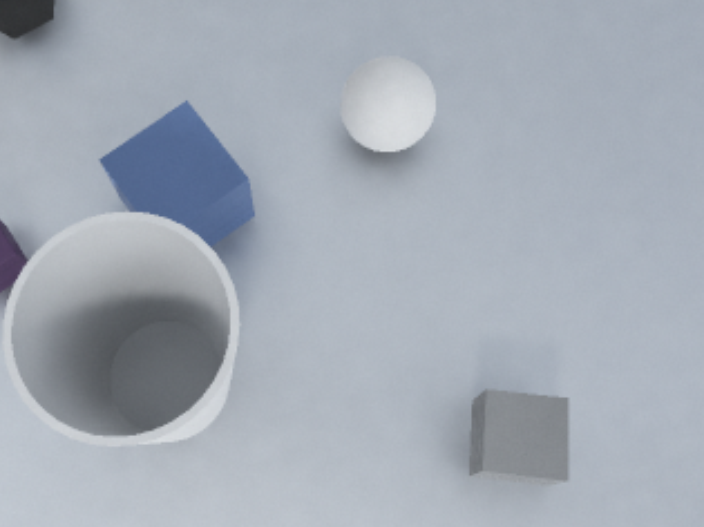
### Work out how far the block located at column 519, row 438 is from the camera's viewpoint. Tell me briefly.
Roughly 0.364m from the viewpoint.

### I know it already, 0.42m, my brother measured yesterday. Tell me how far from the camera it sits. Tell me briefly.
According to the information above, 0.42m.

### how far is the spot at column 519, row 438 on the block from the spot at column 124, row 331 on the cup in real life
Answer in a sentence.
I get 0.196m.

